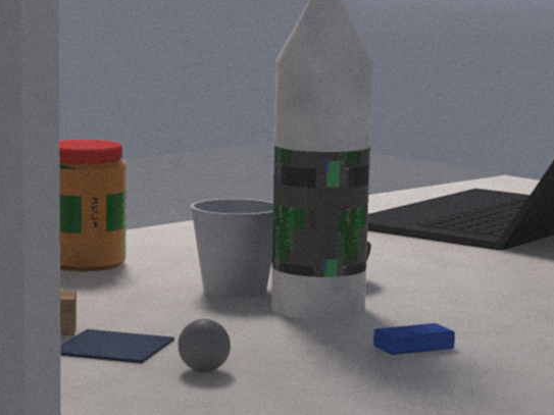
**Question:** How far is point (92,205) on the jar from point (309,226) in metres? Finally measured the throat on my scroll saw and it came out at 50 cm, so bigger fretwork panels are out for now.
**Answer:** about 0.28 m

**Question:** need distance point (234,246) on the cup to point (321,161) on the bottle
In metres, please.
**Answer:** about 0.14 m

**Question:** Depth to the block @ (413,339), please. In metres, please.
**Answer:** about 1.41 m

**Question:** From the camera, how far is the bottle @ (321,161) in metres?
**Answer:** about 1.5 m

